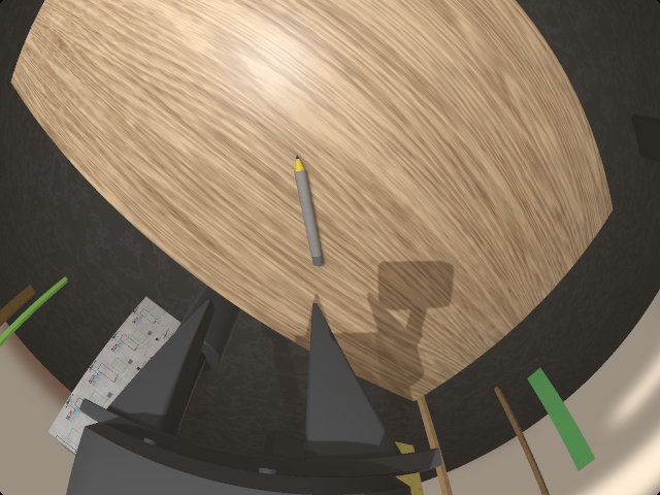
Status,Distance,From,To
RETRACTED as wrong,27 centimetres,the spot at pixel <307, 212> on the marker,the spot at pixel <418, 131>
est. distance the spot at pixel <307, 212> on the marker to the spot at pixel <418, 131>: 15 centimetres
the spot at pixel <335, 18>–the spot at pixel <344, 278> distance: 30 centimetres
